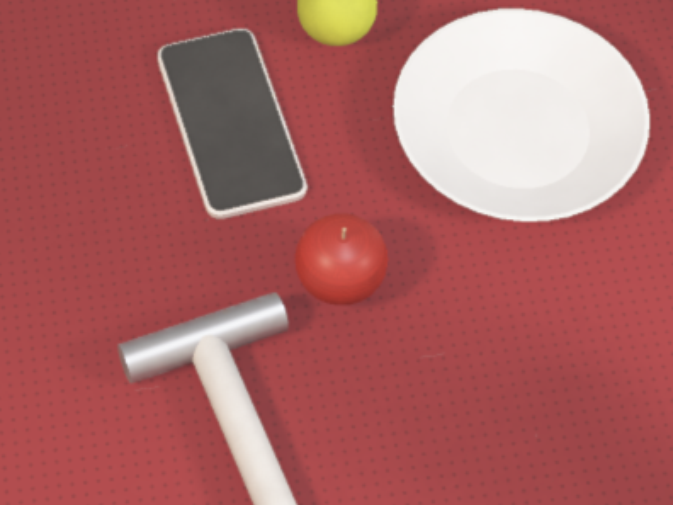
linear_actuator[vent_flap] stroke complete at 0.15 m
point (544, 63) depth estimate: 1.6 m
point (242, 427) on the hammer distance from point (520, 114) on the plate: 0.32 m
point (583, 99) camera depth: 1.59 m
